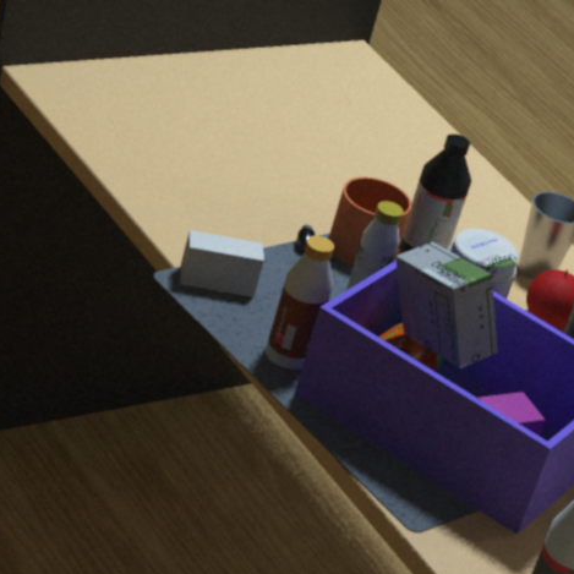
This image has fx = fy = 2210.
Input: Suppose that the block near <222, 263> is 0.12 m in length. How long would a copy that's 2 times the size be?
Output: 0.24 m
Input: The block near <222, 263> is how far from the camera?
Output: About 3.43 m
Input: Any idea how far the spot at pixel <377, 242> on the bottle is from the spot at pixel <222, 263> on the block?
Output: About 0.24 m
